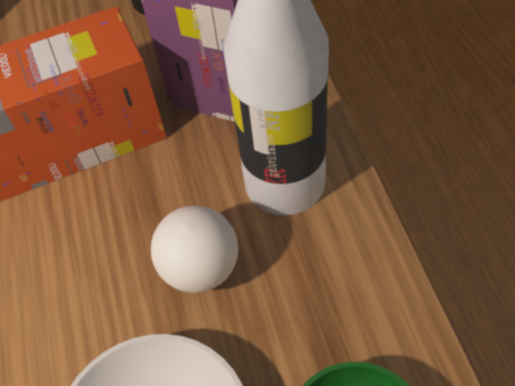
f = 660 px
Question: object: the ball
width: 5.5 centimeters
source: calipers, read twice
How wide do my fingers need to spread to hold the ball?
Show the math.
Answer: Actual span = 5.5 cm (as stated)
There's nothing to calculate: the width is 5.5 cm.
